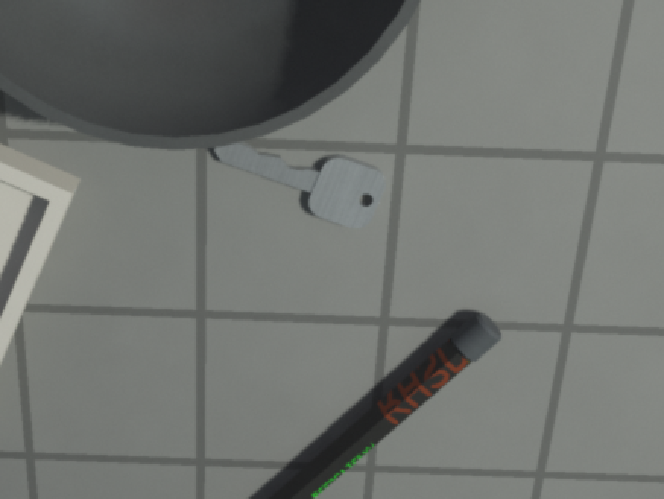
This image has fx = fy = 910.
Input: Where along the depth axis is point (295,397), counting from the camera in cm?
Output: 28.4
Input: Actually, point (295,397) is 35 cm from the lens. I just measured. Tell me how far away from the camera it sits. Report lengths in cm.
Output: 35
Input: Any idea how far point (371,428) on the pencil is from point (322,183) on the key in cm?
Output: 9.7
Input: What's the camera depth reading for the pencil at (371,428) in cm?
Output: 34.3
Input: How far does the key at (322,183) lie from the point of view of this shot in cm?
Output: 30.7
